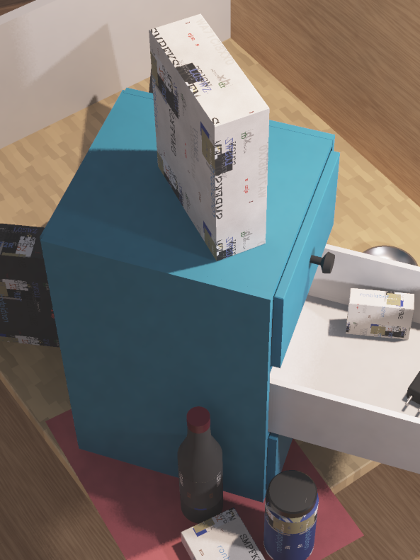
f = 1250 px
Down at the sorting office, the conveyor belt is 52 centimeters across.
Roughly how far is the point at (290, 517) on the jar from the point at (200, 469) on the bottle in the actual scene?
13 centimeters
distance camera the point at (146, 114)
160 centimeters
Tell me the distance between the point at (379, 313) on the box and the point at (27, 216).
70 centimeters
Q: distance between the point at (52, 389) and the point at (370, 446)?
54 centimeters
